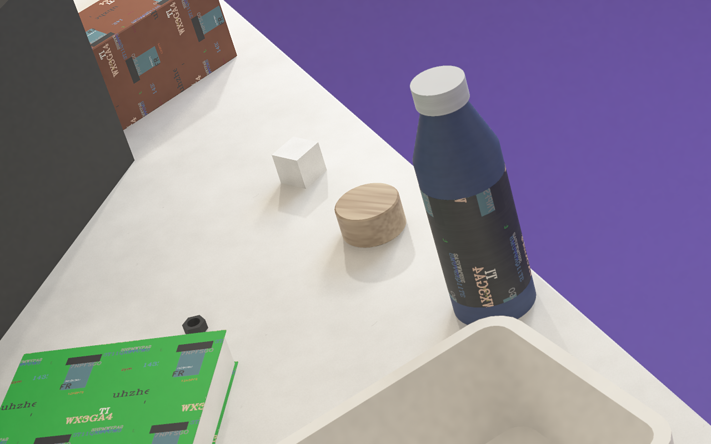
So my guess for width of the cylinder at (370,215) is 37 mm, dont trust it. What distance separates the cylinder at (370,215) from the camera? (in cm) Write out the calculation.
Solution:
True size ≈ 4.1 cm
Edge pixels: (338, 224), (402, 206)
Size in the image = sqrt((402 - 338)^2 + (224 - 206)^2) = 66 px
Focal length ≈ 1740 px
Depth = focal length * true size / size in the image = 1740 * 4.1 / 66 = 108.1 cm
